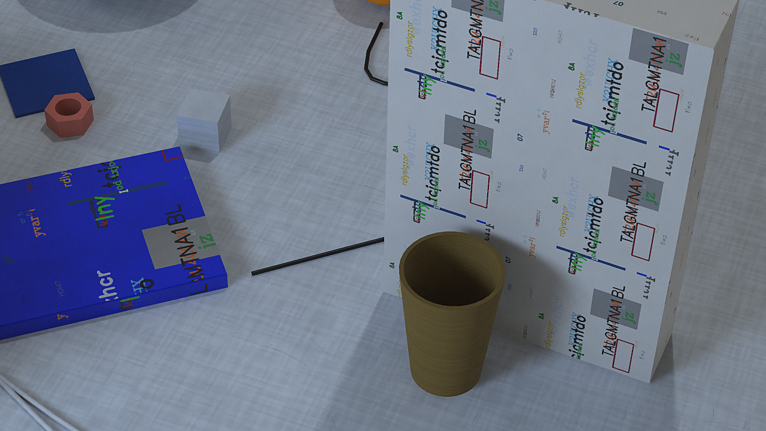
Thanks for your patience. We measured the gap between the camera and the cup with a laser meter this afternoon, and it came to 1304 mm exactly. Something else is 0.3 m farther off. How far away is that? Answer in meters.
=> 1.604 m.
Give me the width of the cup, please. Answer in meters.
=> 0.068 m.
